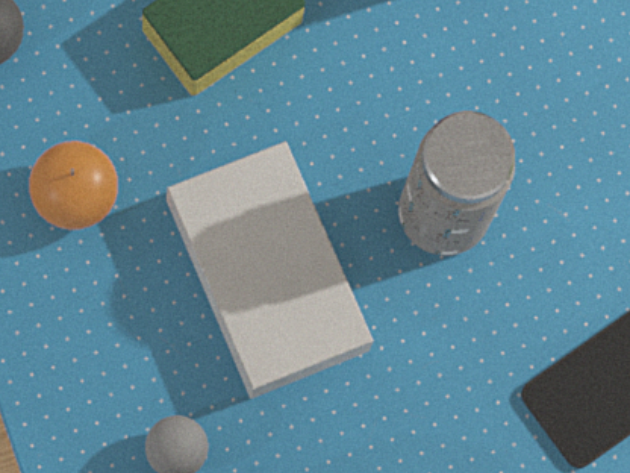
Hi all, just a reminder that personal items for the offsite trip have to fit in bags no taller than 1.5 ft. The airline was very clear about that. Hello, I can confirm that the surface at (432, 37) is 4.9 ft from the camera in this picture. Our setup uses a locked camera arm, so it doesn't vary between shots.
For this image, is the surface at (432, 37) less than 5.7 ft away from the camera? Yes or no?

yes

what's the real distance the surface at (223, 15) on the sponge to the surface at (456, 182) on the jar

0.6 ft

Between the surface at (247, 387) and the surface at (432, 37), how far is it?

0.8 ft

